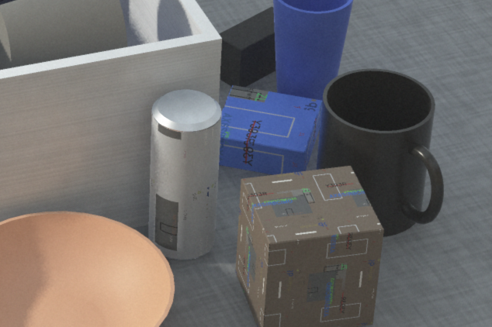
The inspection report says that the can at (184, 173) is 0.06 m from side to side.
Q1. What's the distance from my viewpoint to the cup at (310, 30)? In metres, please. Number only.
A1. 1.81

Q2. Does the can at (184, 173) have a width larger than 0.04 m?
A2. Yes

